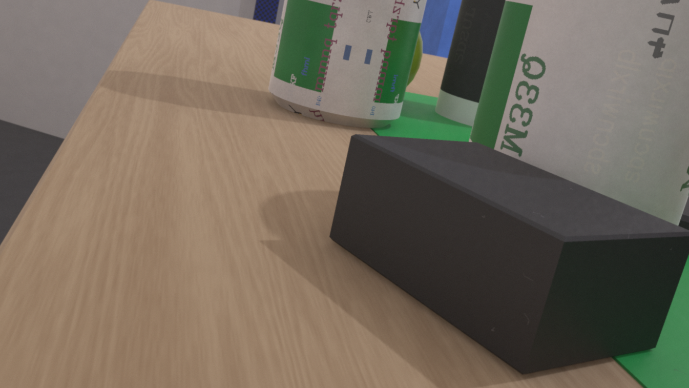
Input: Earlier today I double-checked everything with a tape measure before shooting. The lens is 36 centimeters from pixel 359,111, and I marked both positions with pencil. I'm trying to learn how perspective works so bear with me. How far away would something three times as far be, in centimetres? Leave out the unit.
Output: 108
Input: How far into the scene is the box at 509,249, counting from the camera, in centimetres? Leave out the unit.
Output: 15.2
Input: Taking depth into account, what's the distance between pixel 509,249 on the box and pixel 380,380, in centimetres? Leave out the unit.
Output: 3.8
